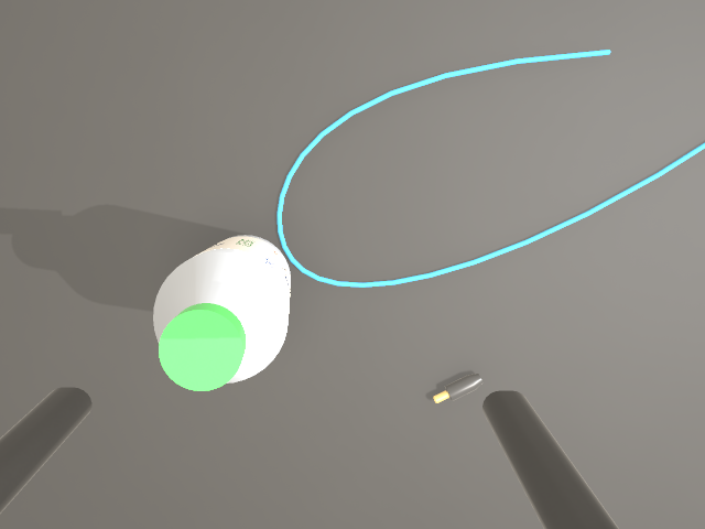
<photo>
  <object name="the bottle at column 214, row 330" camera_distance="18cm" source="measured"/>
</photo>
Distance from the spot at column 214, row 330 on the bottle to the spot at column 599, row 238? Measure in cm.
Straight line: 27.5cm.
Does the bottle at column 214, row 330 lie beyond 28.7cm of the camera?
No.
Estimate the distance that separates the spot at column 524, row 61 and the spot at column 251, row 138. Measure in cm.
It comes to 17.1cm.
